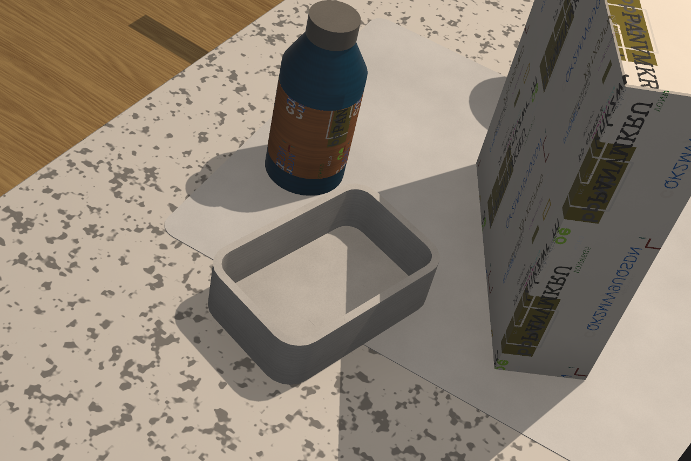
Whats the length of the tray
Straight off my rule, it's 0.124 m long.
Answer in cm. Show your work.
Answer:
Real size ~ 12.4 cm, as given
No estimate is needed, so the answer is 12.4 cm.
